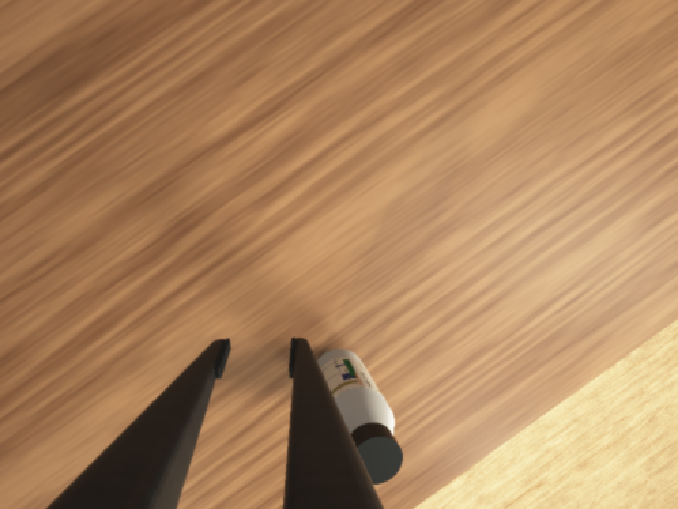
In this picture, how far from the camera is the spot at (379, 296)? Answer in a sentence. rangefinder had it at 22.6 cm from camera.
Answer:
The spot at (379, 296) has a depth from the camera of 22.6 cm.
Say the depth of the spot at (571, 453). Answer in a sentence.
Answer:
The spot at (571, 453) sits 105.3 cm from the camera.
